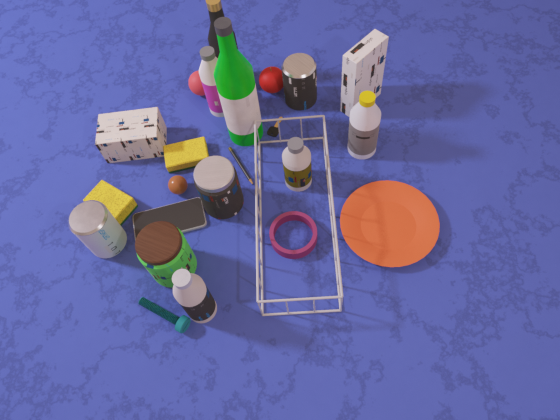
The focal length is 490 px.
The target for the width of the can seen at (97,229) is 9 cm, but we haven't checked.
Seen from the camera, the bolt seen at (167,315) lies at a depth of 89 cm.
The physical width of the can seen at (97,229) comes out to 7 cm.
